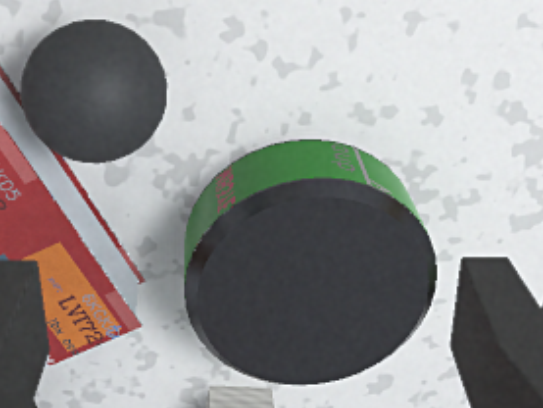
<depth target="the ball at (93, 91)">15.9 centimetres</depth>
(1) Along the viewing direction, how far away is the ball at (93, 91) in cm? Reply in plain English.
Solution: 15.9 cm.
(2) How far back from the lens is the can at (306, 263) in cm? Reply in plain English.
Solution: That's 19.2 cm.
